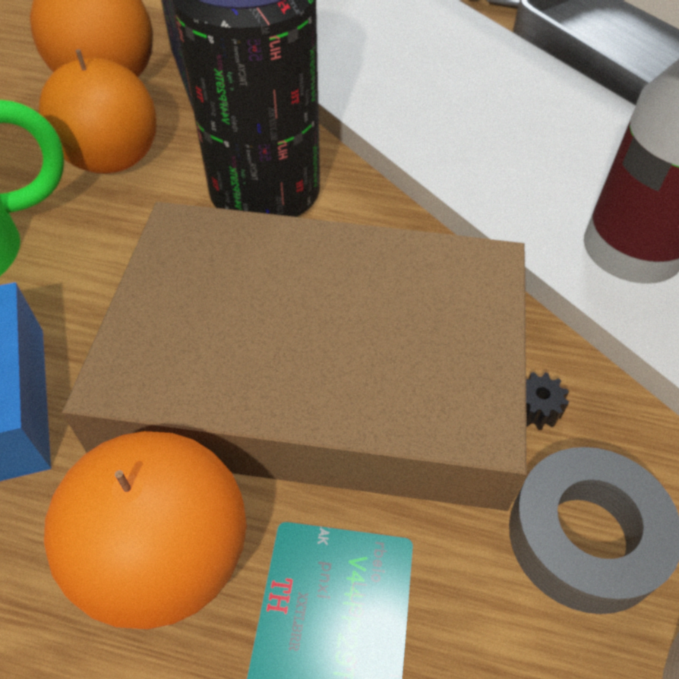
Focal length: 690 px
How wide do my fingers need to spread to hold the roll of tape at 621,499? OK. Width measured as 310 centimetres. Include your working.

310 centimetres can't be right, so I'll go by the picture.
Distance from the camera: about 26.3 cm
Endpoints: (531, 580), (654, 478)
Size in the image = sqrt((654 - 531)^2 + (580 - 478)^2) = 160 px
Physical size = distance from the camera * size in the image / focal length = 26.3 * 160 / 690 = 6.1 cm
